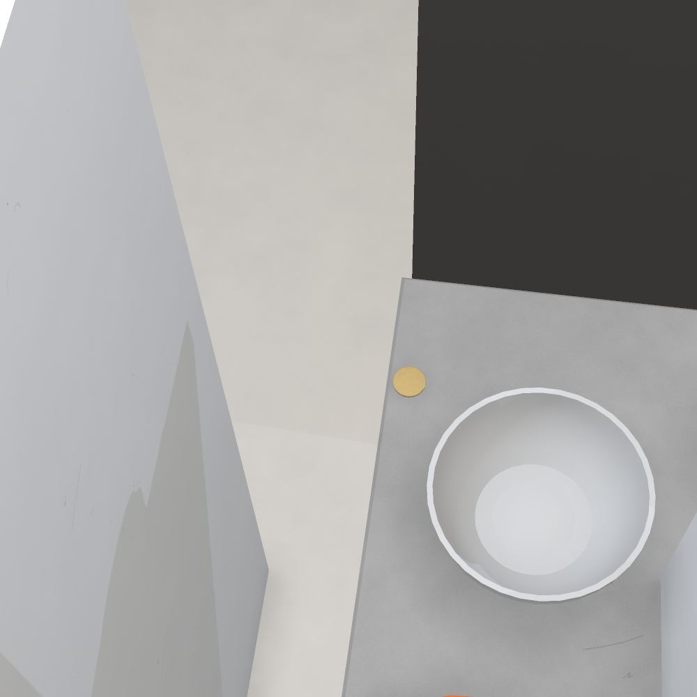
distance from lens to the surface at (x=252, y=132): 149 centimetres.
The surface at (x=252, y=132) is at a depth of 149 centimetres.
